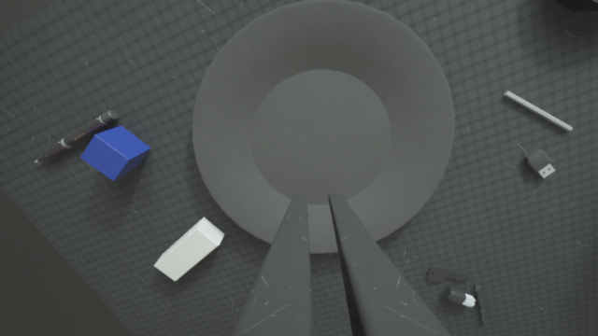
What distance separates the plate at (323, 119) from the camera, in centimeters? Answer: 25.5 cm
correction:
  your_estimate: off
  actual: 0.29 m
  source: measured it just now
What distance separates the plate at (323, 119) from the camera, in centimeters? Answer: 29 cm
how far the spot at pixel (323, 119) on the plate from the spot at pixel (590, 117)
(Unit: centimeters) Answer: 28.7 cm
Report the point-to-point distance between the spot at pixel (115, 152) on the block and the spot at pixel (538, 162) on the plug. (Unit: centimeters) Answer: 45.7 cm
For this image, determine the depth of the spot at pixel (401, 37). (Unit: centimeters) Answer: 24.3 cm
